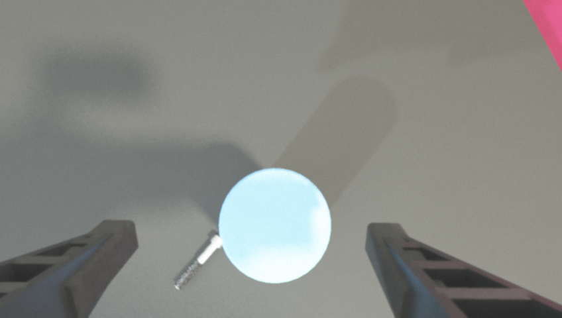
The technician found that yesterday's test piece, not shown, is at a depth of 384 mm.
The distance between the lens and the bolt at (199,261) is 181 mm.
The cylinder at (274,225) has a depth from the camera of 125 mm.
